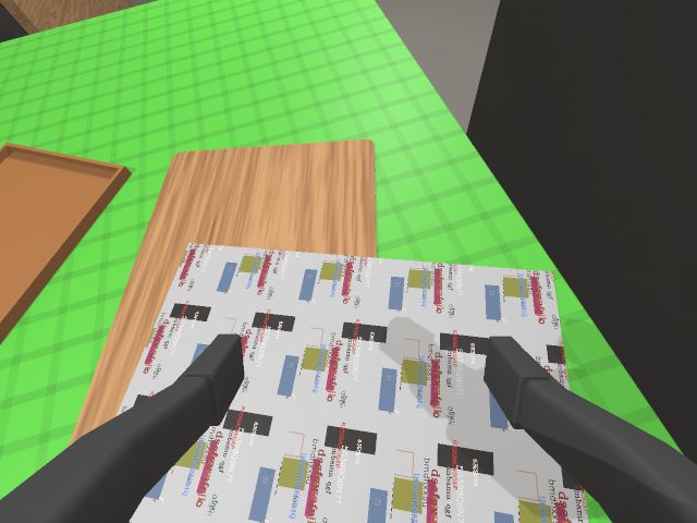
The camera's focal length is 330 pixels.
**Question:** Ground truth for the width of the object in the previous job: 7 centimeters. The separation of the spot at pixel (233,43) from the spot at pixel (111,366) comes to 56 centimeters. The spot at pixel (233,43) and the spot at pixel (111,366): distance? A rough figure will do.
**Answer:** 56 centimeters

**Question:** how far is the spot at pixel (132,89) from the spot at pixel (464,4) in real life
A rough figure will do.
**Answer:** roughly 224 centimeters

